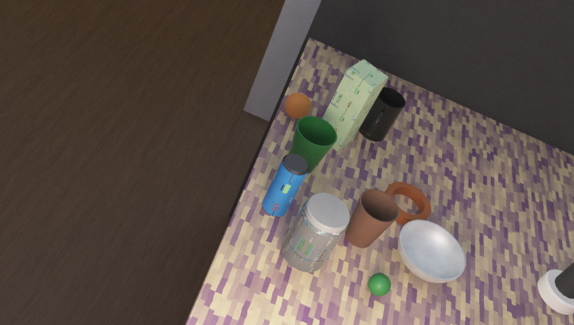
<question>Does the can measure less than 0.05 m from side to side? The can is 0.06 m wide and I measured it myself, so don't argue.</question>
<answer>No.</answer>
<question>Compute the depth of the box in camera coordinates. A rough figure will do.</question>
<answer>Approximately 1.51 m.</answer>
